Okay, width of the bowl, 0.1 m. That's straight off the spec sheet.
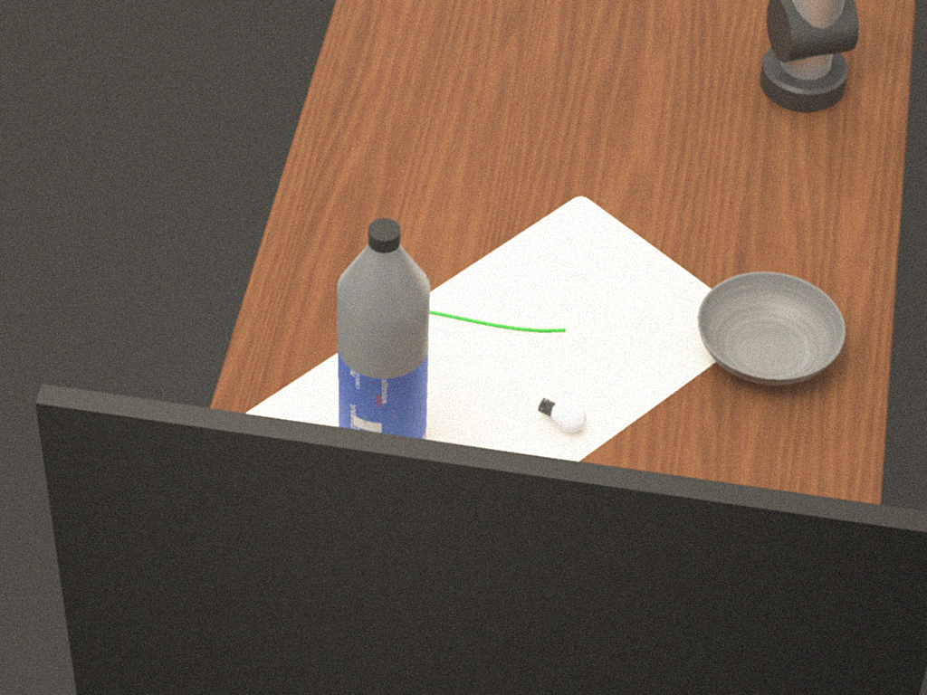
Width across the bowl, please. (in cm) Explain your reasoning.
True size ≈ 10.0 cm (your figure)
So the width is 10.0 cm.
